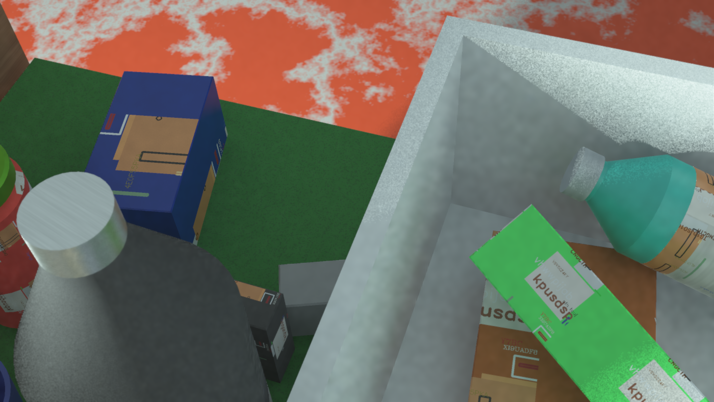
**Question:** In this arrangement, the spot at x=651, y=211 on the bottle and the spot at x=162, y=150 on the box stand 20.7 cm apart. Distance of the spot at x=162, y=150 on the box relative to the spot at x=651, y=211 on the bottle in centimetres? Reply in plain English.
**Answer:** 20.7 cm

